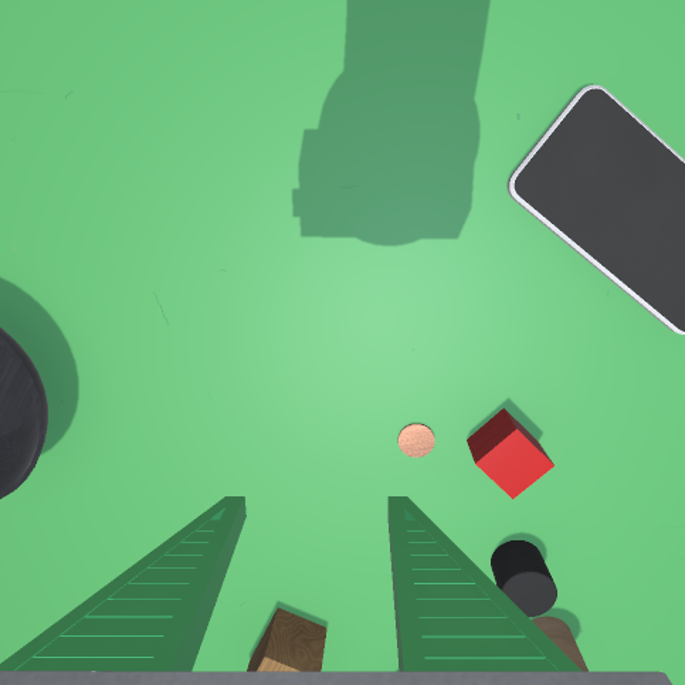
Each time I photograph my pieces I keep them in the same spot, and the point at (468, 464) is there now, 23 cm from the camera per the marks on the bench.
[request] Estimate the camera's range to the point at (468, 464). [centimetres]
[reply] 23 centimeters
